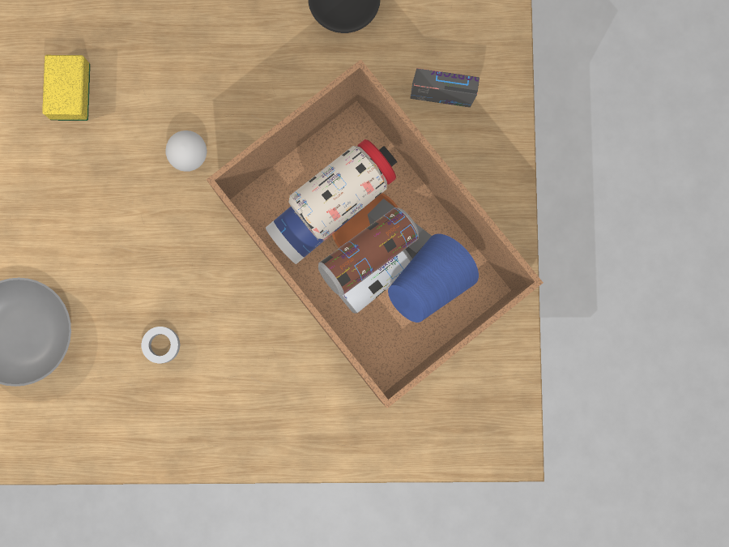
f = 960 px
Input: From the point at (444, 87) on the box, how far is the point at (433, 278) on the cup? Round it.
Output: 0.3 metres
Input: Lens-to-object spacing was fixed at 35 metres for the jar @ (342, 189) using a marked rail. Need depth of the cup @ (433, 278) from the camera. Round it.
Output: 1.3 metres
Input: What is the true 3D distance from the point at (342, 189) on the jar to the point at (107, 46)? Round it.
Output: 0.5 metres
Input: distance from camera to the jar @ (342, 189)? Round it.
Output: 35 metres can't be right. It looks like about 1.3 metres.
